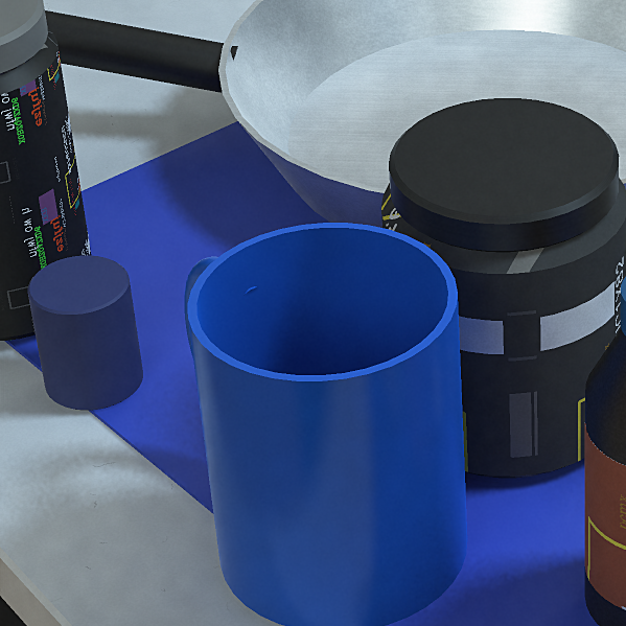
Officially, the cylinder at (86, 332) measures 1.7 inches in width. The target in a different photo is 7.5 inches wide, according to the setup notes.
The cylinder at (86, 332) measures 1.7 inches across.
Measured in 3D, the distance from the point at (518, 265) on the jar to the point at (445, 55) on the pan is 14.9 inches.
